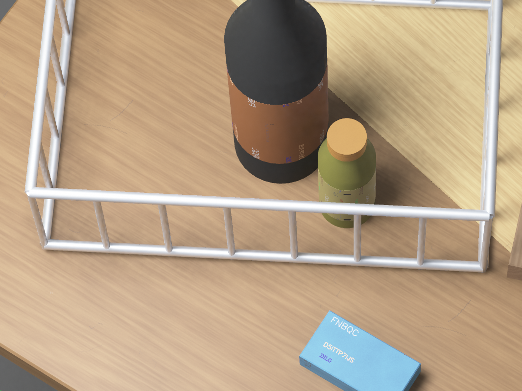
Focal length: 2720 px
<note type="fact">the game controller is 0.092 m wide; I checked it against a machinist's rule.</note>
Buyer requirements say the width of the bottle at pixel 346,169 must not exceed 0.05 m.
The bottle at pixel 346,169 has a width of 0.04 m.
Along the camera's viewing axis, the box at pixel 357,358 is 2.08 m out.
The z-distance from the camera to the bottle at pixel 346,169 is 2.06 m.
